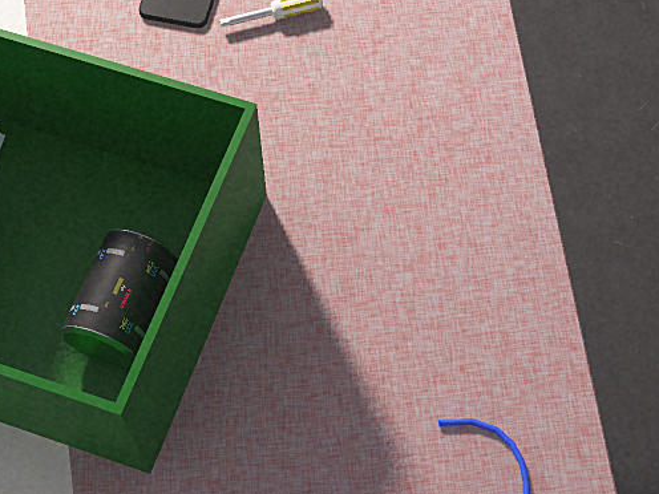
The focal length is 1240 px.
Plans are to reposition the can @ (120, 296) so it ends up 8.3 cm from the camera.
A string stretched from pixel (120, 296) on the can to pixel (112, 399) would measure 10.2 cm.
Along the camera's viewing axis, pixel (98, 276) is 111.8 cm out.
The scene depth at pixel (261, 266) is 120.2 cm.
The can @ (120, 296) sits 110.6 cm from the camera.
